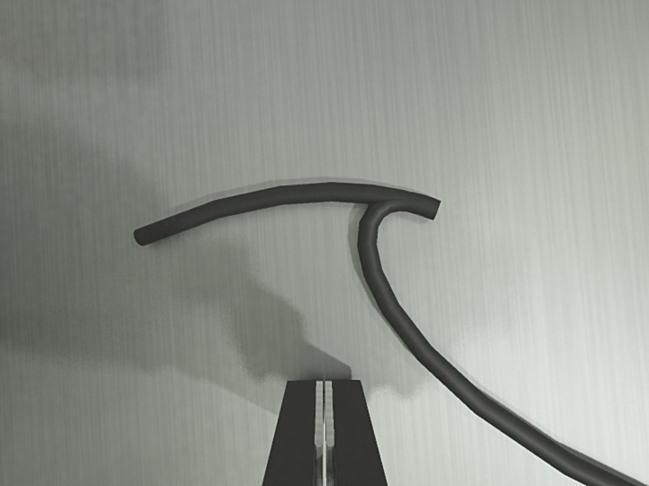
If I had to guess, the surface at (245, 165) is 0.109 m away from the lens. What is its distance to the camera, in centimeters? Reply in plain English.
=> Around 11.8 centimeters.
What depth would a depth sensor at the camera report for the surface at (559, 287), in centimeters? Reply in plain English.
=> 10.4 centimeters from the camera.
